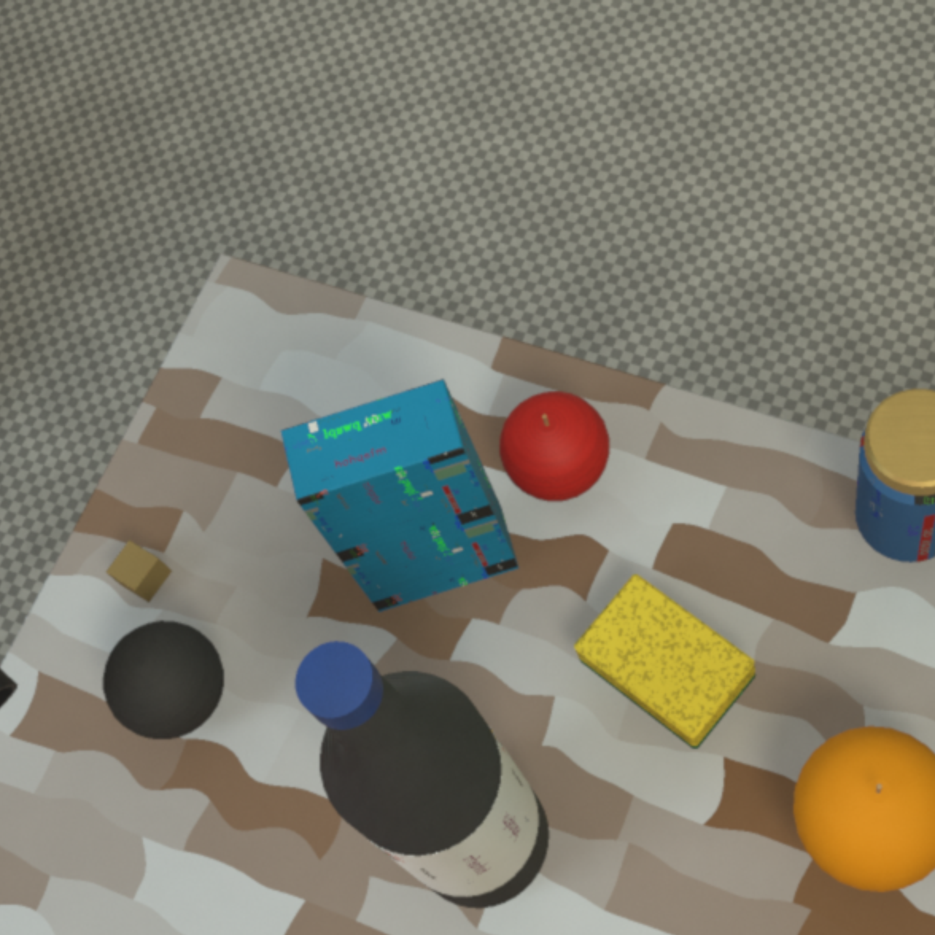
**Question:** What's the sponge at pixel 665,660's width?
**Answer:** Probably around 57mm.

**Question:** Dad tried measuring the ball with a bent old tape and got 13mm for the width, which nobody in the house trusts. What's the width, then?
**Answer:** Probably around 64mm.

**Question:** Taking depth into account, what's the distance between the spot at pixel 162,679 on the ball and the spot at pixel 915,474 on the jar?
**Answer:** About 415mm apart.

